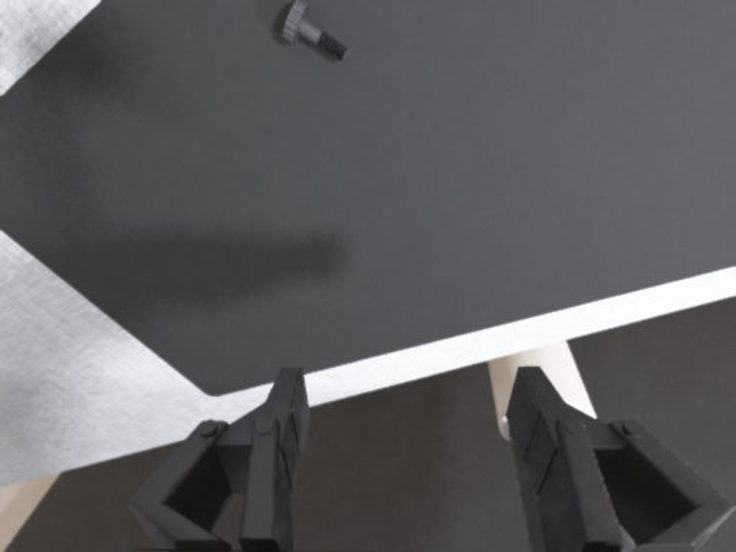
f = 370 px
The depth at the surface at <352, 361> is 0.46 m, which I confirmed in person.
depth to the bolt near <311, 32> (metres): 0.232
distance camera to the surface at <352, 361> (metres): 0.46
